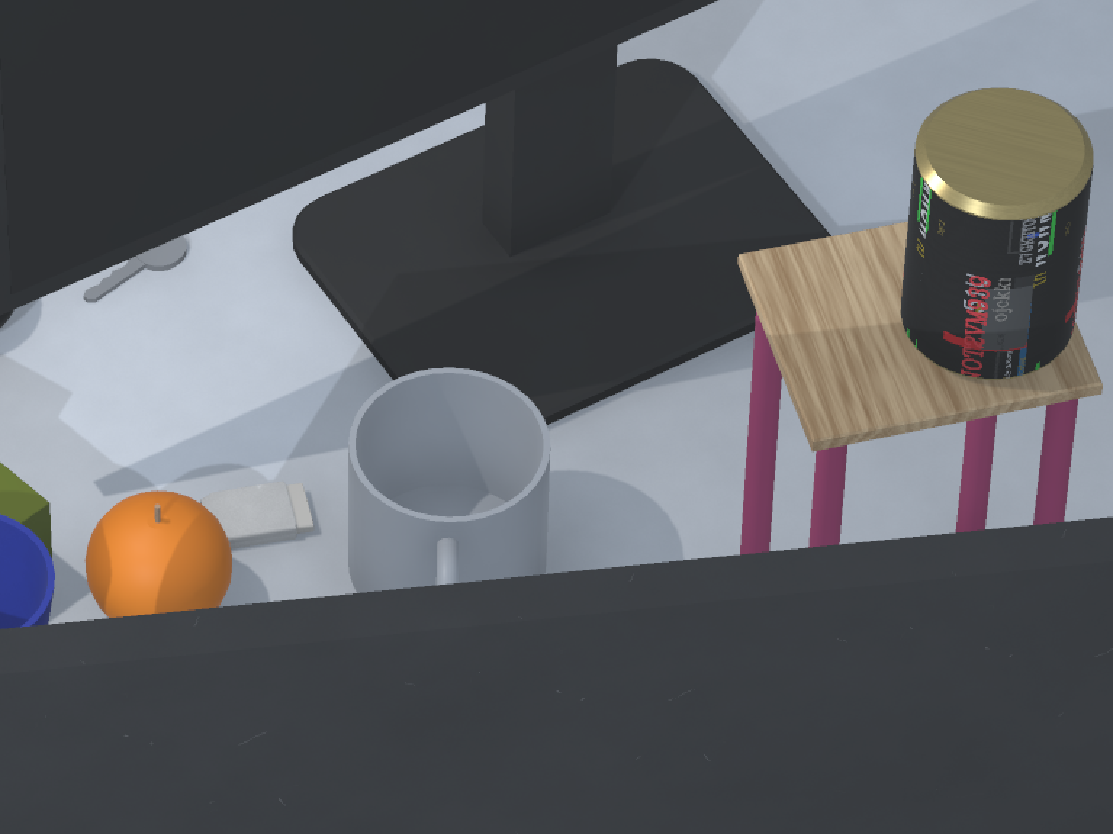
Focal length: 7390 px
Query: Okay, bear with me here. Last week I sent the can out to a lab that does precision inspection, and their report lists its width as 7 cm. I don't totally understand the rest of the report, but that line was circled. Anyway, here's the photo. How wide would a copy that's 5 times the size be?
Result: 35 cm
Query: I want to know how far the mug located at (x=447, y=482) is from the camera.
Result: 324 cm
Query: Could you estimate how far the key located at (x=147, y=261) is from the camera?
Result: 333 cm
